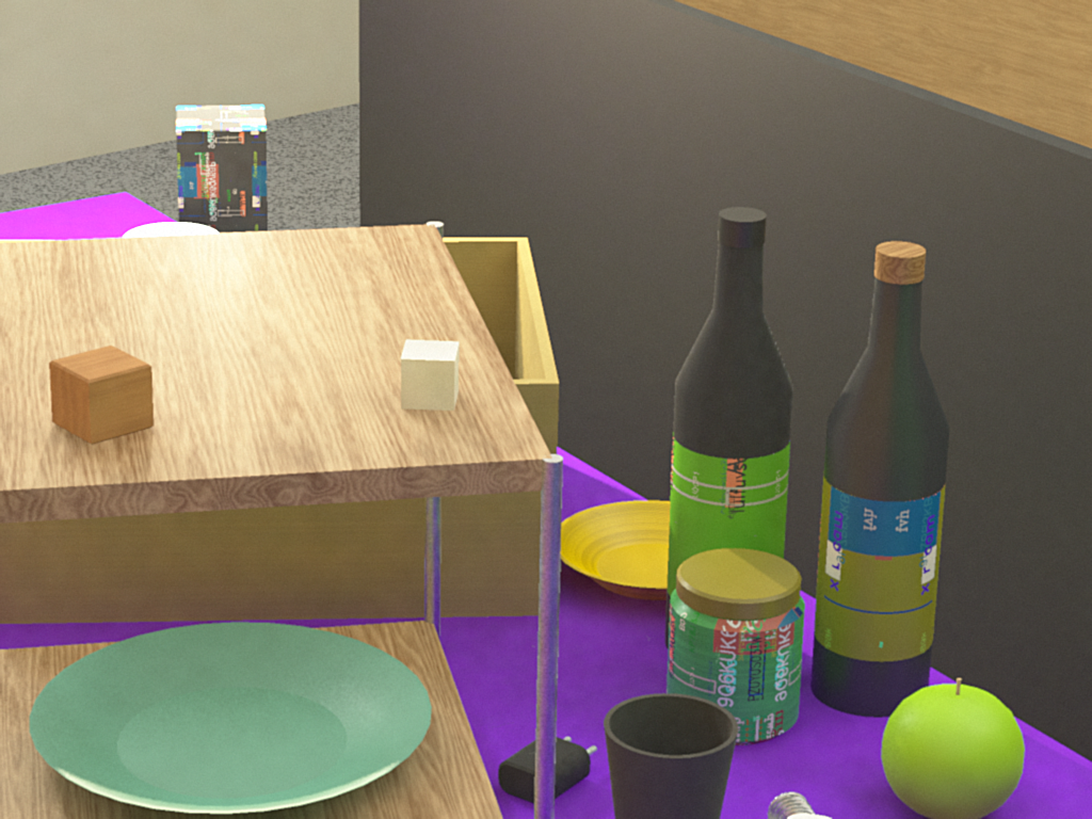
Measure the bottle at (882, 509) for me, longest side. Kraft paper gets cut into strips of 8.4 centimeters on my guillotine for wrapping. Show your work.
Distance from the camera ≈ 174.1 cm
Edges: (865, 715), (902, 242)
Size in pixels = √((902 − 865)² + (715 − 242)²) = 474 px
Focal length ≈ 2800 px
Actual size = distance from the camera × size in pixels ÷ focal length = 174.1 × 474 ÷ 2800 = 29.5 cm
